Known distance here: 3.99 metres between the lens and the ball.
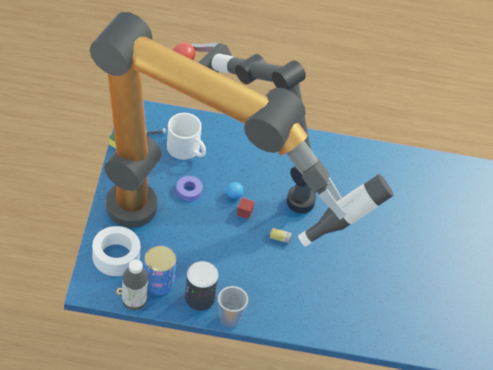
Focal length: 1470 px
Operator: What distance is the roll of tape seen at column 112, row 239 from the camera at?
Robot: 3.88 metres.
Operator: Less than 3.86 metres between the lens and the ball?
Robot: no
